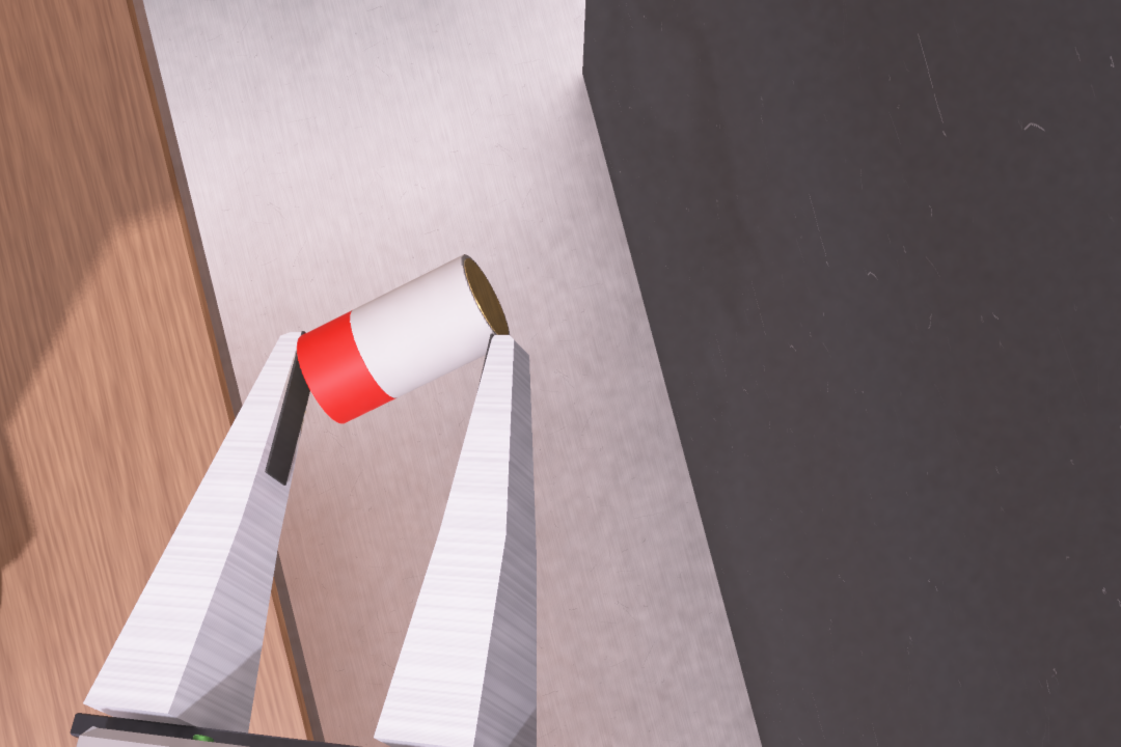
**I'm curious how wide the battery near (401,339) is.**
roughly 0.025 m

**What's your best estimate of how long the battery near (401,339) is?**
roughly 0.054 m

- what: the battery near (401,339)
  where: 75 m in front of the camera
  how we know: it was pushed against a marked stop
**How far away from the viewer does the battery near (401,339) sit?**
Roughly 0.494 m. The 75 m figure must have the wrong number or unit.

